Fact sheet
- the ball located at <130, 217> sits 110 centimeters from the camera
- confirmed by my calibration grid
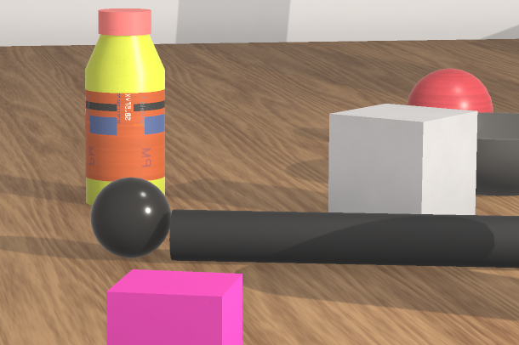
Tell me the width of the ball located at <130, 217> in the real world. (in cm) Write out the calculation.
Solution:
Distance from the camera = 110.0 cm (from the question)
Endpoints: (91, 217), (170, 217)
Apparent size = 170 - 91 = 79 px
Focal length ~ 2150 px
True size = distance from the camera * apparent size / focal length = 110.0 * 79 / 2150 = 4.0 cm
